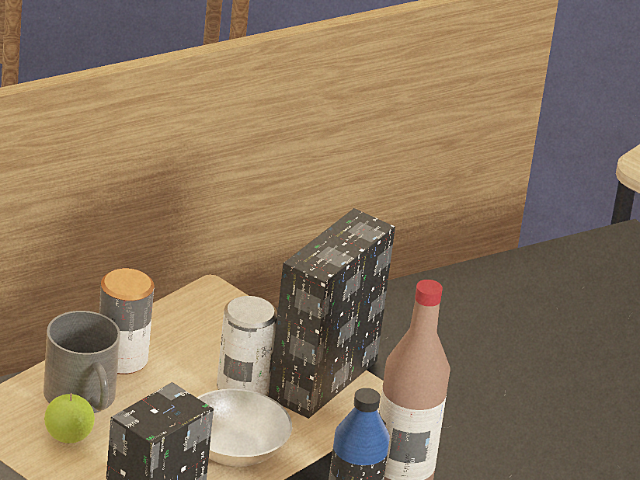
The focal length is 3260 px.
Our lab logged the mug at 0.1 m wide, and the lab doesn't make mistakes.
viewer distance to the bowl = 4.5 m
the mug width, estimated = 0.1 m
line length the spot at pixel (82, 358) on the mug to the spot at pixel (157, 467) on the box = 0.3 m
